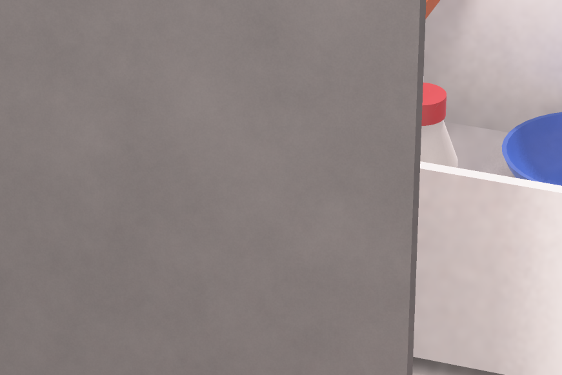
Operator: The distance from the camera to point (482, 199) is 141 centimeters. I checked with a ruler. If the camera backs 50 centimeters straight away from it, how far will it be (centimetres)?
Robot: 191 centimeters
